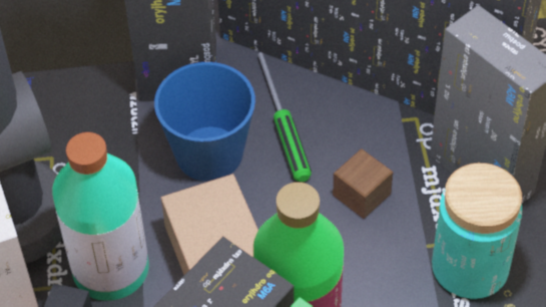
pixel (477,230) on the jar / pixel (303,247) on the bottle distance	16.3 centimetres.
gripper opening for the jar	6.2 centimetres.
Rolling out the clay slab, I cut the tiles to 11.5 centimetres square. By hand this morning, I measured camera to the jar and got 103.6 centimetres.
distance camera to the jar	103.6 centimetres.
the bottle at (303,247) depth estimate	95.1 centimetres.
